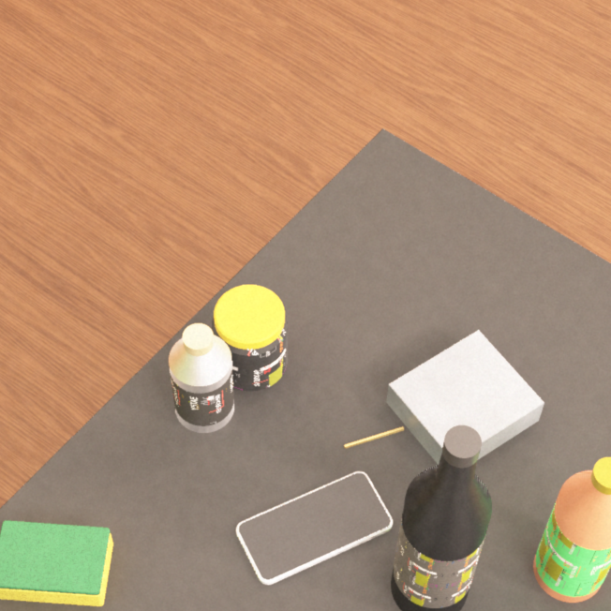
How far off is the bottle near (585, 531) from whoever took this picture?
120 cm

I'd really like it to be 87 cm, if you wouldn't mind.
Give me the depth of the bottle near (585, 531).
120 cm

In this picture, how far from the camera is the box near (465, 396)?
141 cm

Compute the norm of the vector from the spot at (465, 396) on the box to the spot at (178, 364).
30 cm

